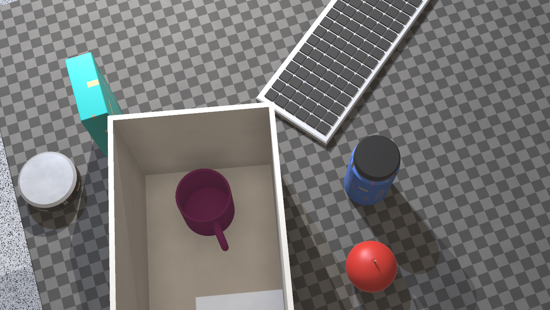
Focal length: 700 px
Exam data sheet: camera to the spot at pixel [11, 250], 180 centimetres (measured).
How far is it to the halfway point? That would be 90 centimetres.
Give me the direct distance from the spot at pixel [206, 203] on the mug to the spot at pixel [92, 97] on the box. It comes to 23 centimetres.
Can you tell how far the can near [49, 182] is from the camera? The depth is 97.2 centimetres.
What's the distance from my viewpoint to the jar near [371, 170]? That's 88.1 centimetres.
